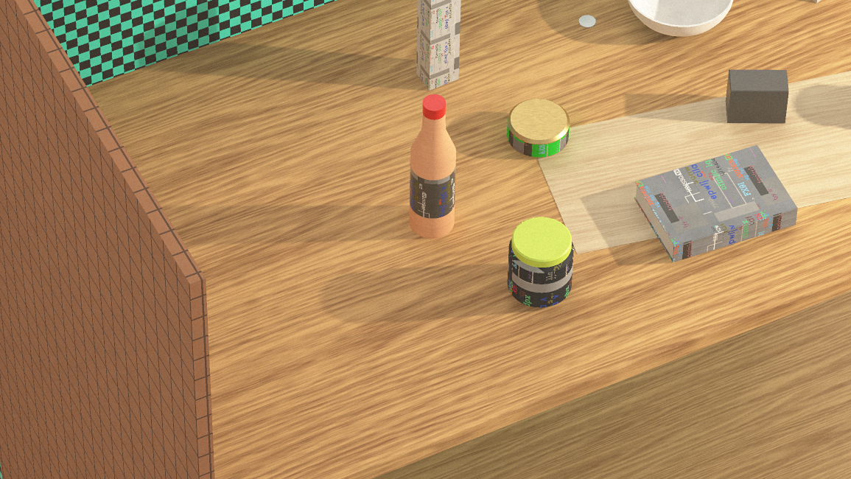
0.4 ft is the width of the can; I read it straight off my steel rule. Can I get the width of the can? From what you told me, 0.4 ft.
